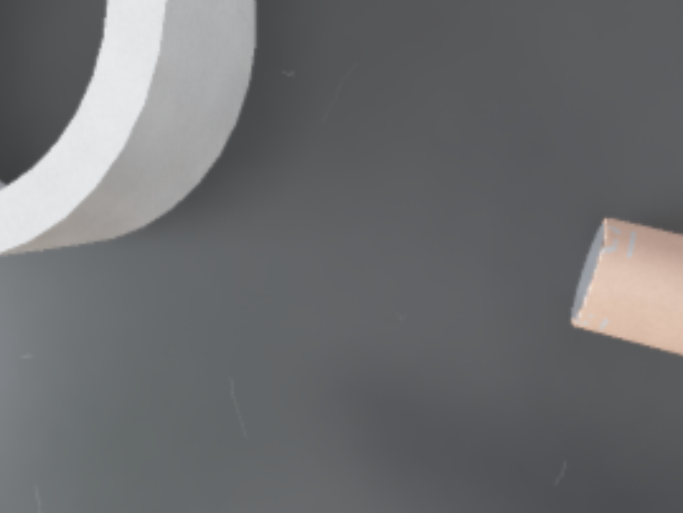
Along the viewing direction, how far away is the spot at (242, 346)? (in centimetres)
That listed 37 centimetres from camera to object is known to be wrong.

18.8 centimetres

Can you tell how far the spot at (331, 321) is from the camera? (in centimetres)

18.4 centimetres

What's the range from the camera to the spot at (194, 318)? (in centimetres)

19 centimetres

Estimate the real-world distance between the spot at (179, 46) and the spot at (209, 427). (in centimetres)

9.1 centimetres

